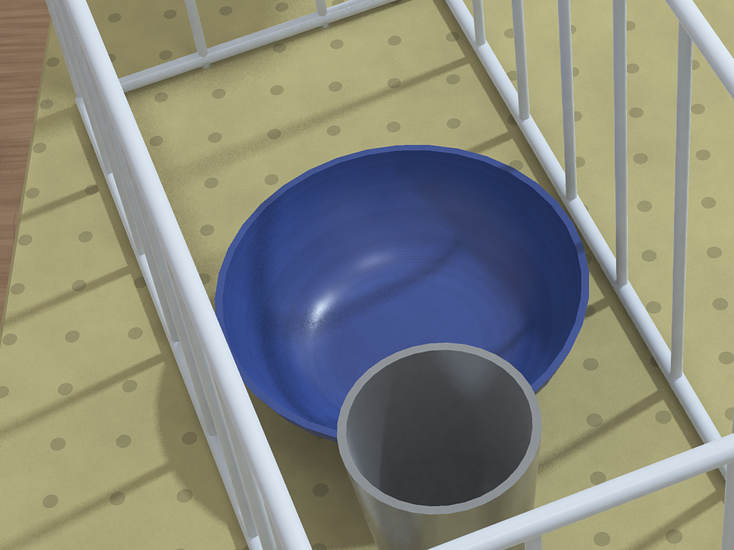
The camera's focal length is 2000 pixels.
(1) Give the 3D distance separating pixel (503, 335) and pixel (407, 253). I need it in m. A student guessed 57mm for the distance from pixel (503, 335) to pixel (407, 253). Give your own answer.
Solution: 0.058 m
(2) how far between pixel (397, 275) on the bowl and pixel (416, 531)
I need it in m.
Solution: 0.202 m
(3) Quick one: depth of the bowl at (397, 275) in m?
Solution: 0.833 m
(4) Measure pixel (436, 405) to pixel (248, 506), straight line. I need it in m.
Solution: 0.092 m
